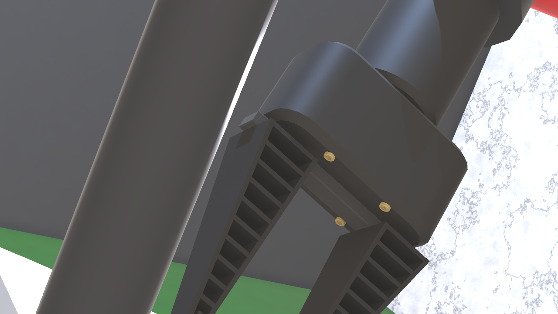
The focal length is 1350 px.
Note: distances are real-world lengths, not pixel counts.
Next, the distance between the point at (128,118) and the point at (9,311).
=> I'd say 15.1 inches.
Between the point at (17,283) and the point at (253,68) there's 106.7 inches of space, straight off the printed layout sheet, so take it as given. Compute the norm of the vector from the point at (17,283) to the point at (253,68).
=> The stated value is 106.7 inches.
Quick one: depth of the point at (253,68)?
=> The depth is 162.4 inches.
